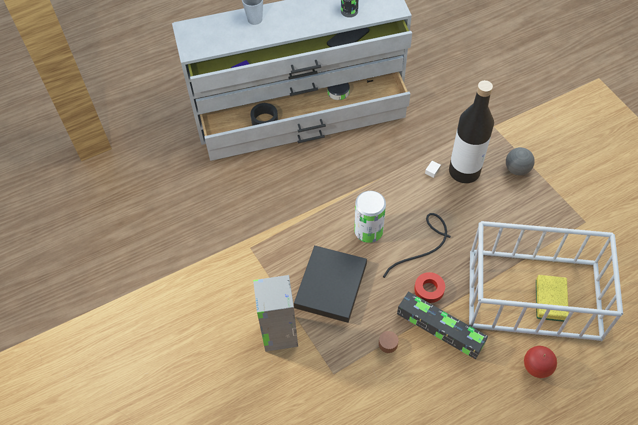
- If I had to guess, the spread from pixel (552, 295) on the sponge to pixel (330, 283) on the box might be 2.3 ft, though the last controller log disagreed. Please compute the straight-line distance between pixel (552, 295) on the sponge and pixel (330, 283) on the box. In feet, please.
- 1.6 ft
